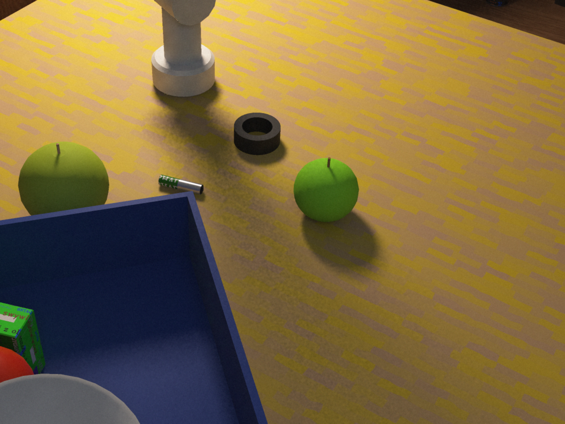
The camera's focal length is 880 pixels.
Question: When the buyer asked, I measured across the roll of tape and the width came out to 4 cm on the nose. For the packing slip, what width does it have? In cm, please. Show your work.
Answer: Real size ~ 4.0 cm (as stated)
Answer: 4.0 cm
